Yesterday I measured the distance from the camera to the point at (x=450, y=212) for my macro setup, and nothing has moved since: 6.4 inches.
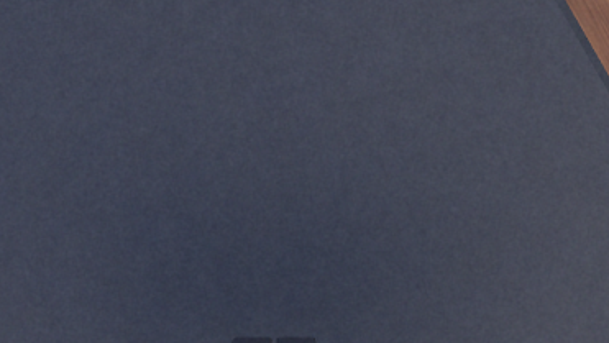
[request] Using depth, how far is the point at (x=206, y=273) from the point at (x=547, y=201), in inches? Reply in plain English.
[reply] The distance from the point at (x=206, y=273) to the point at (x=547, y=201) is 2.7 inches.
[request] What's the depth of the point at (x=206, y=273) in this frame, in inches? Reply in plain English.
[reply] The distance between the lens and the point at (x=206, y=273) is 6.9 inches.
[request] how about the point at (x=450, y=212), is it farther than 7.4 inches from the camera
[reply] No
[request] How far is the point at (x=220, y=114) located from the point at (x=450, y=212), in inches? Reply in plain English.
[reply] Between the point at (x=220, y=114) and the point at (x=450, y=212), the distance is 1.9 inches.
